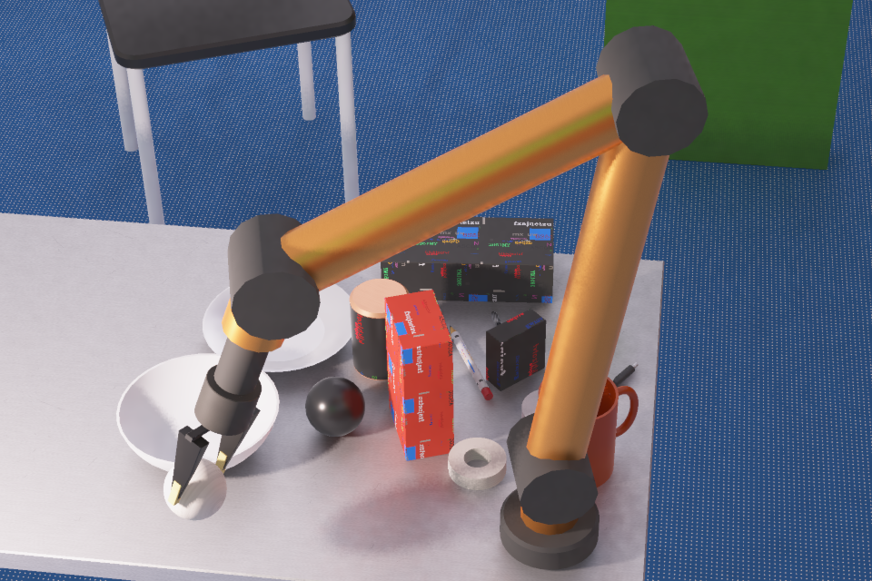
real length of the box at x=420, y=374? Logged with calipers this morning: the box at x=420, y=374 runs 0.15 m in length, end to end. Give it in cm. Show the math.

Physical size ≈ 15.0 cm (as stated)
There's nothing to calculate: the length is 15.0 cm.
